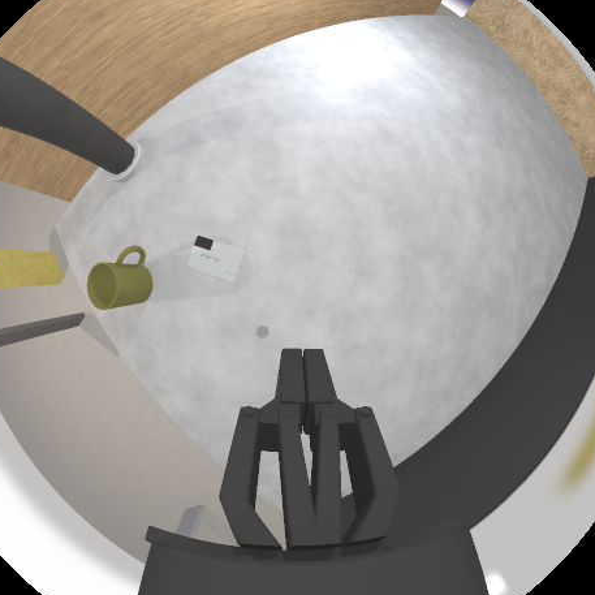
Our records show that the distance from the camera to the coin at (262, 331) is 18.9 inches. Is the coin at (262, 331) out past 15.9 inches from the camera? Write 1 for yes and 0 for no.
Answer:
1
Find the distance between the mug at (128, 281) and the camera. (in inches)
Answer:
14.6 inches from the camera.
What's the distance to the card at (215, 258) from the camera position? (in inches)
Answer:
That's 18.3 inches.
